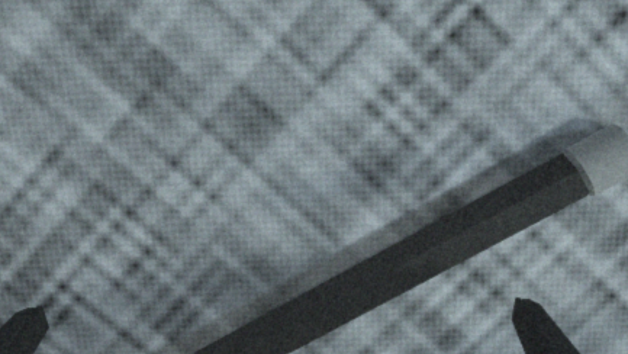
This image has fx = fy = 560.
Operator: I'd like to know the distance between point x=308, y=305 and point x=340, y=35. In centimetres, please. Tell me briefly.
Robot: The segment joining point x=308, y=305 and point x=340, y=35 has a length of 6 cm.
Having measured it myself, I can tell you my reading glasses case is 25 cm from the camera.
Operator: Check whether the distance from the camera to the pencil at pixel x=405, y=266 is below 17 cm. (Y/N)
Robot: Y
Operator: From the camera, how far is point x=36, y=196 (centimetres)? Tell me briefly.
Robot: The z-distance from the camera to point x=36, y=196 is 12 cm.
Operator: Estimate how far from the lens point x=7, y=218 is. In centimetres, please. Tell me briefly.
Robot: Relative to the camera, point x=7, y=218 sits at a depth of 12 cm.
